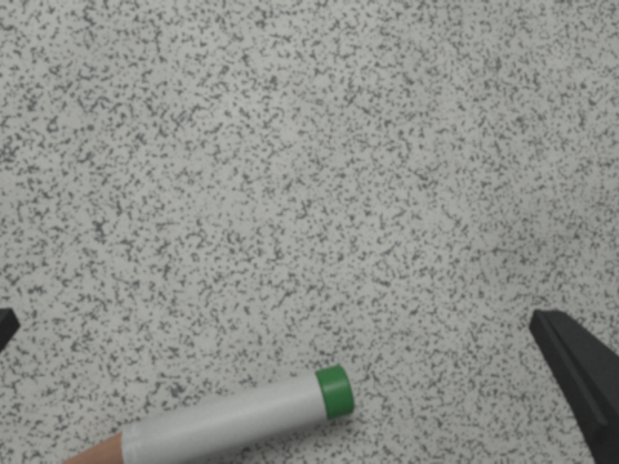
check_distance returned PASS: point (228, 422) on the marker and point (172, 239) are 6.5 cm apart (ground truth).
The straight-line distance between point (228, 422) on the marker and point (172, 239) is 6.5 cm.
